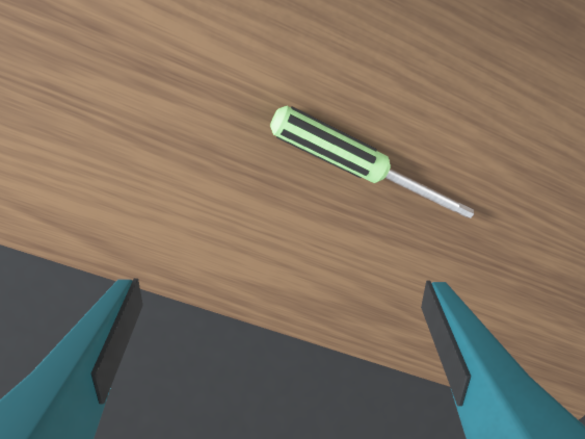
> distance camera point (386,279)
I'd say 11.2 inches.
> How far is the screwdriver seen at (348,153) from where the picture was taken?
9 inches.
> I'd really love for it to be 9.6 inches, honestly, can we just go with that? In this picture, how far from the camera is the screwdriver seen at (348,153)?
The depth is 9 inches.
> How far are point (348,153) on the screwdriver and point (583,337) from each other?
I get 8.3 inches.
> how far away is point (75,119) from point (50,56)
Estimated: 1.2 inches.
